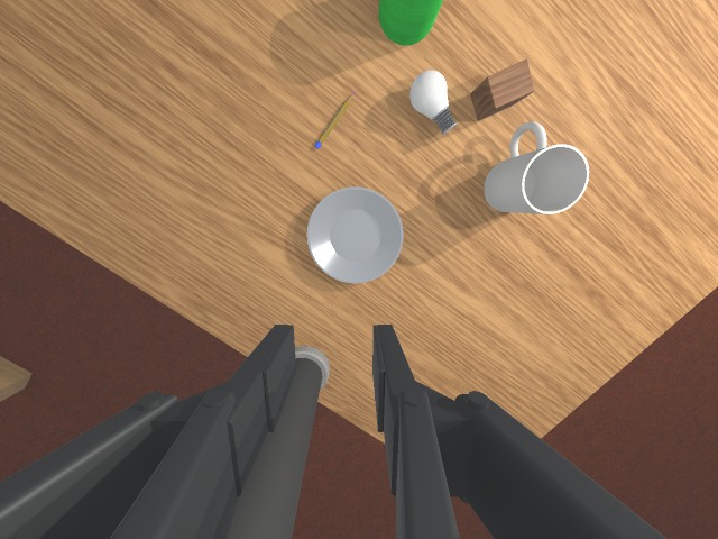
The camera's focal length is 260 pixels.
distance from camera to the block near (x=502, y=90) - 32 cm
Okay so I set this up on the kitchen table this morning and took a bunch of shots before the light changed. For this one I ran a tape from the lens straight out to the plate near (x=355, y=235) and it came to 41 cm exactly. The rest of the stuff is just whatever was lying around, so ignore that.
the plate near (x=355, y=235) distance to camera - 41 cm
